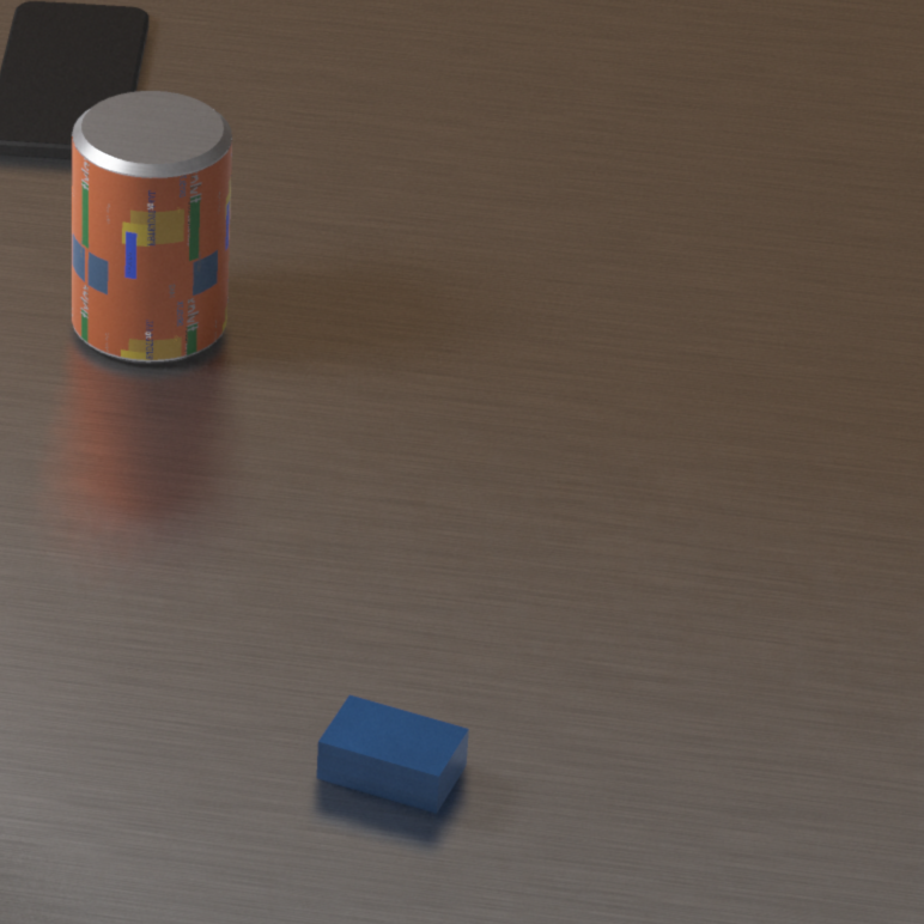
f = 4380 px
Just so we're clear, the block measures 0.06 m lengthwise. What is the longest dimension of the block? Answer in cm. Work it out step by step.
True size = 6.0 cm, as given
Answer: 6.0 cm
